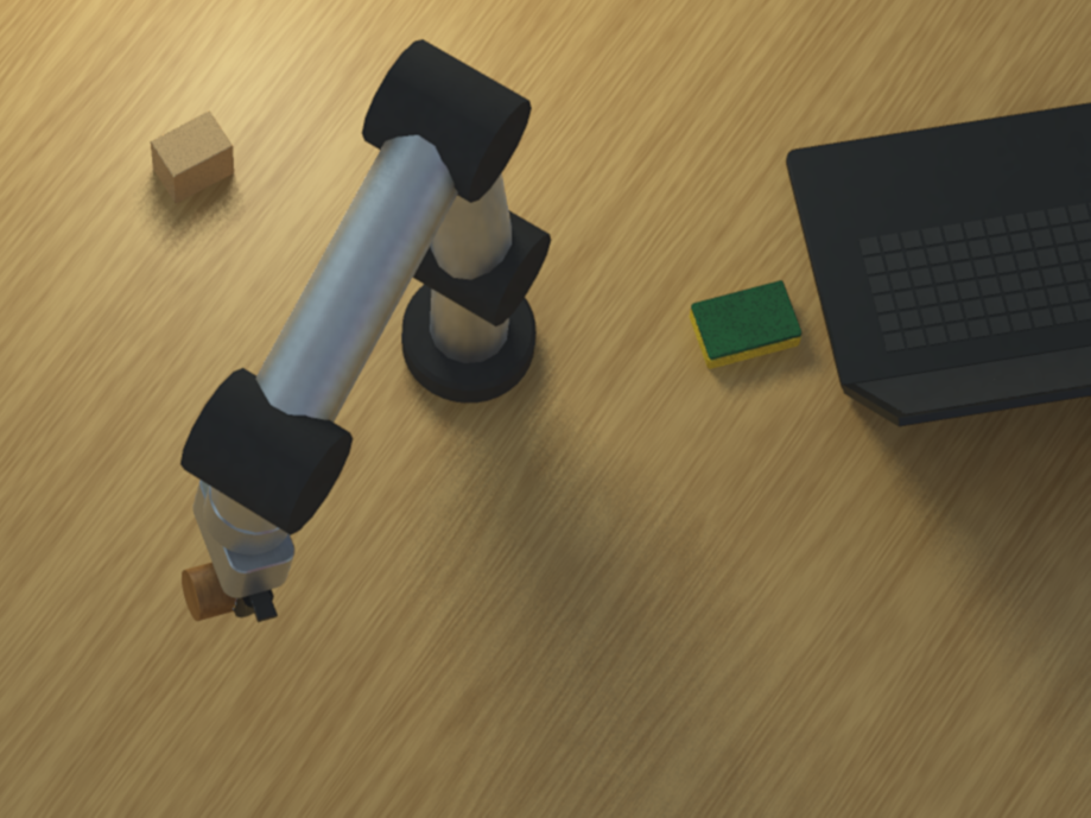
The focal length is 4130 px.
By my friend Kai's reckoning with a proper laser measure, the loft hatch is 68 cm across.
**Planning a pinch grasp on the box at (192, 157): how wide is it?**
7 cm

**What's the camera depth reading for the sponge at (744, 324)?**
361 cm

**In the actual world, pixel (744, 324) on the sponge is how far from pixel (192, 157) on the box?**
51 cm

